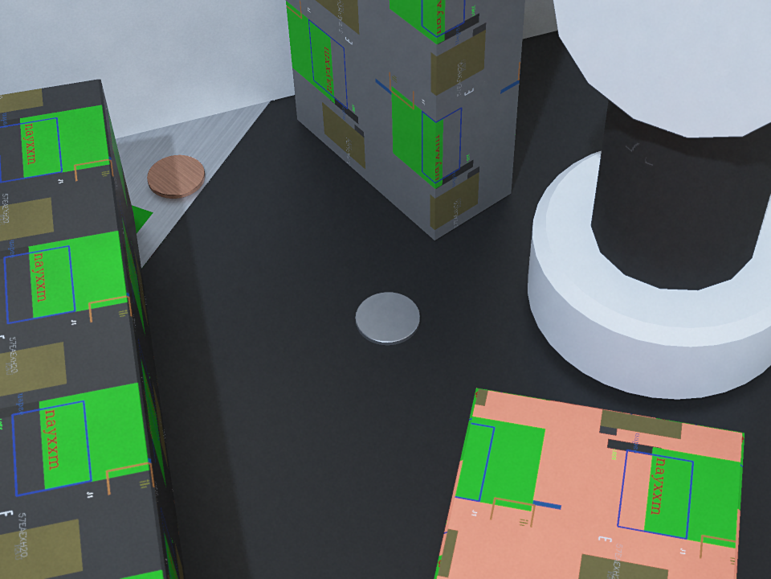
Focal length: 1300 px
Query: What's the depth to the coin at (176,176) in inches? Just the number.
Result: 19.1
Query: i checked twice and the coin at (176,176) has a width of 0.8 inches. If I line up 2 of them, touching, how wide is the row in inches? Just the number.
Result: 1.6
